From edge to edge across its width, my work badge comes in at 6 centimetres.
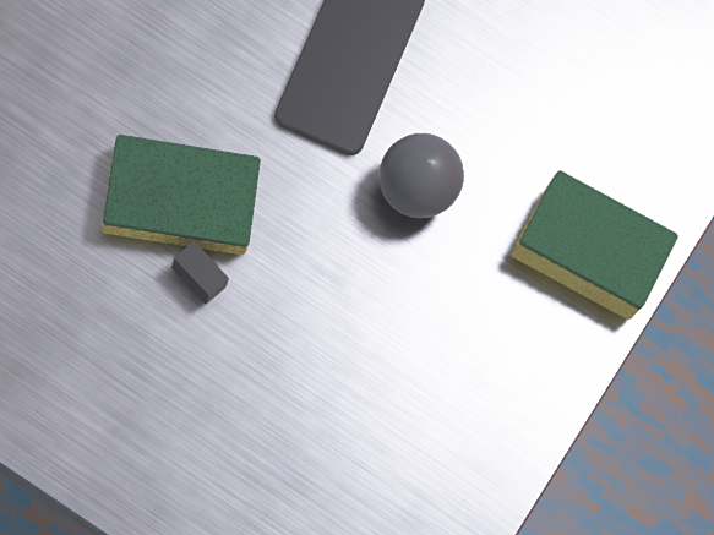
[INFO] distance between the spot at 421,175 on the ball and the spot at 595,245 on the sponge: 15 centimetres
